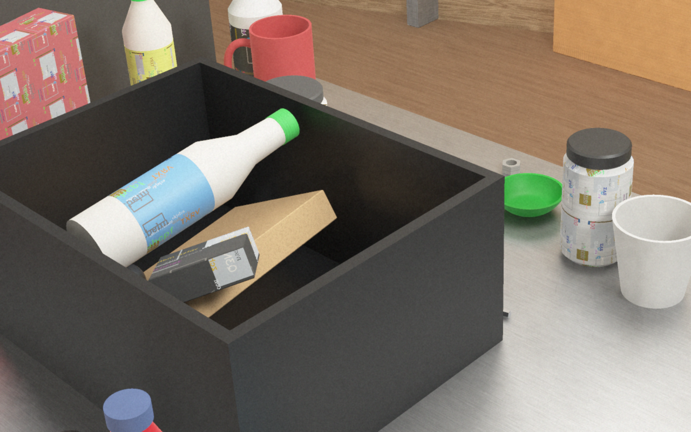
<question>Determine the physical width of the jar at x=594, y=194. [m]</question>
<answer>Around 0.061 m across.</answer>
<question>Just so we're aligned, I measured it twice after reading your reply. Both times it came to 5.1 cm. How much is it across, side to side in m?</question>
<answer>0.051 m</answer>
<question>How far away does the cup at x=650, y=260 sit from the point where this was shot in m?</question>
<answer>The camera is 0.888 m from the cup at x=650, y=260.</answer>
